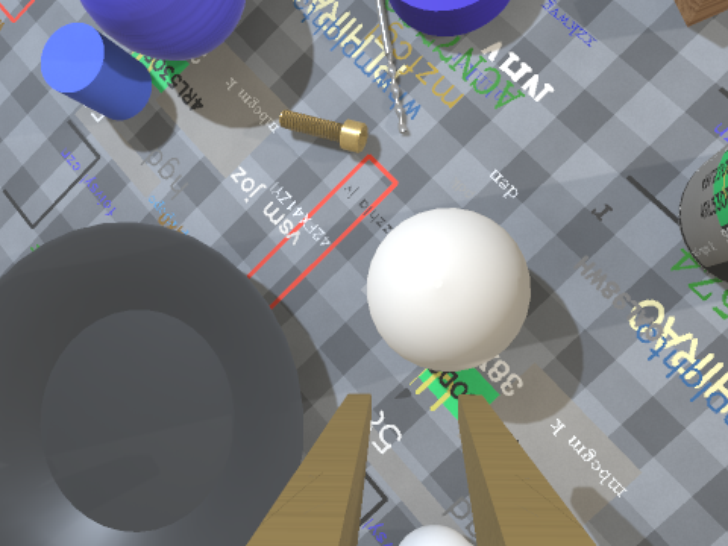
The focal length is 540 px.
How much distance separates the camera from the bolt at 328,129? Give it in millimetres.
About 227 mm
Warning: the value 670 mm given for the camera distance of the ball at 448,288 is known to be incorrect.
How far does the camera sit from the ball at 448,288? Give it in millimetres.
About 160 mm
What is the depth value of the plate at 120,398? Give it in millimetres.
About 245 mm
